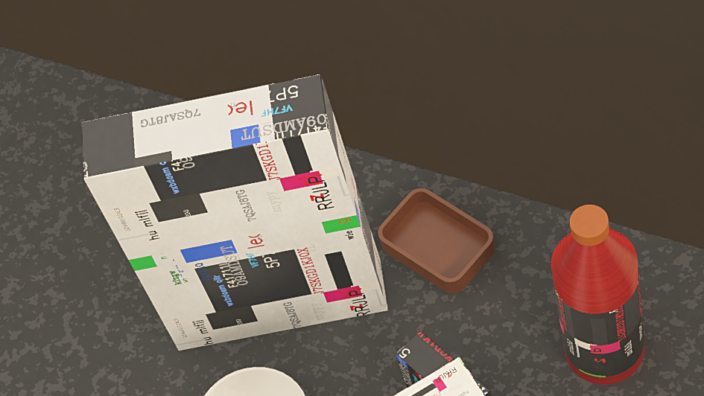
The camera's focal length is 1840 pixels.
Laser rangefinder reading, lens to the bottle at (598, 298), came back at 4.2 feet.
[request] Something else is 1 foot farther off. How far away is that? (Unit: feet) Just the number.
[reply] 5.2
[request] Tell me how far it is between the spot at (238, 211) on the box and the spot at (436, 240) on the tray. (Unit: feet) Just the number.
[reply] 0.7
